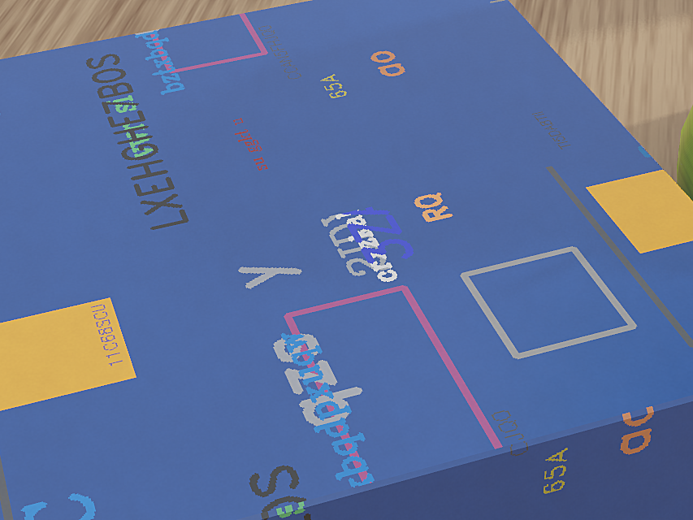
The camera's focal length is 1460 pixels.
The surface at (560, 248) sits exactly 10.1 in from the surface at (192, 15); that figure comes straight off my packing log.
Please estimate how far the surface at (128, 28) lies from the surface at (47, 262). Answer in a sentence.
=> The Euclidean distance from the surface at (128, 28) to the surface at (47, 262) measures 8.8 in.
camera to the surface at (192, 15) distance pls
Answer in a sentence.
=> In camera coordinates, the surface at (192, 15) has a depth of 21.7 in.
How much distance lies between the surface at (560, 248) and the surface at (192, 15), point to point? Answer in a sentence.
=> The direct distance between the surface at (560, 248) and the surface at (192, 15) works out to 10.1 in.
